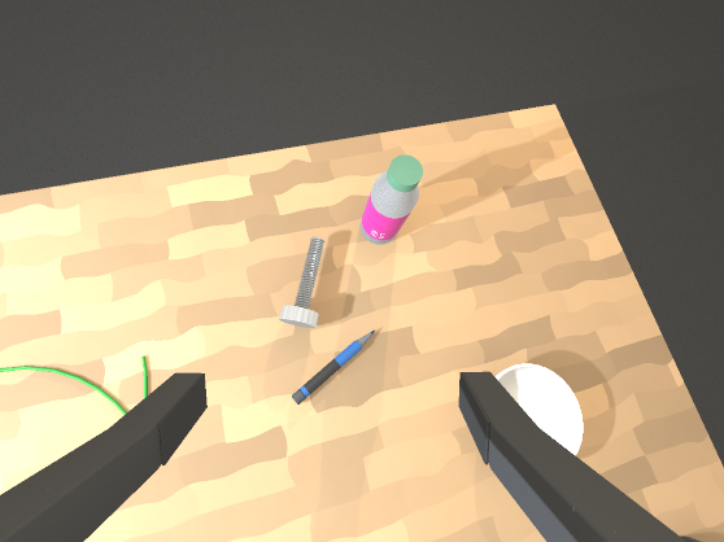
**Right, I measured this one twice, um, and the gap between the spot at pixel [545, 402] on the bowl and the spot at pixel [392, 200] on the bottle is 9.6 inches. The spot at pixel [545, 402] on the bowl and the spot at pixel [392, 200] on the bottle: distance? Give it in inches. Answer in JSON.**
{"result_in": 9.6}

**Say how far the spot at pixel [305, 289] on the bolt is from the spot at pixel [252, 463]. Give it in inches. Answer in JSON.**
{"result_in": 6}

